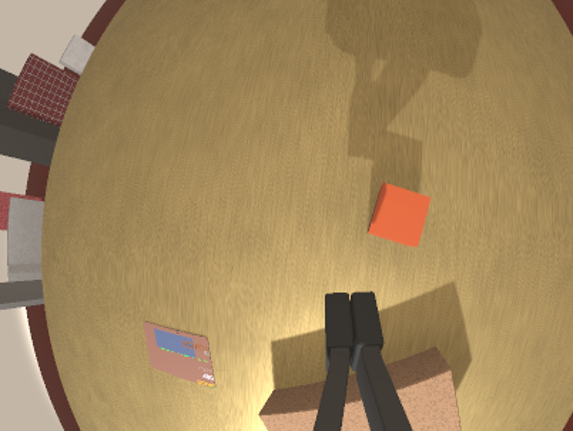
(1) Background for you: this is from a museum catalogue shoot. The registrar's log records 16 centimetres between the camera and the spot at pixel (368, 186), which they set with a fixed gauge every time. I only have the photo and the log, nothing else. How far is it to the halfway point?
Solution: 8 centimetres
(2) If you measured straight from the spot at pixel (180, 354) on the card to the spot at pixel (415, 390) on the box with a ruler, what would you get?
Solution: 20 centimetres
